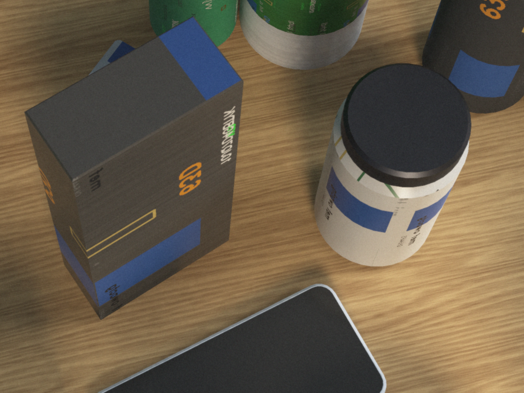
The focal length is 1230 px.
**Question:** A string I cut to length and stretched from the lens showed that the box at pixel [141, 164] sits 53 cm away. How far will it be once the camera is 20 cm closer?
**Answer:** 33 cm.

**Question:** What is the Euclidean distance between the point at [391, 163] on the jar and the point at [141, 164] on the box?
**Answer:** 12.6 cm.

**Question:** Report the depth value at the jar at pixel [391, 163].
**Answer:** 58.1 cm.

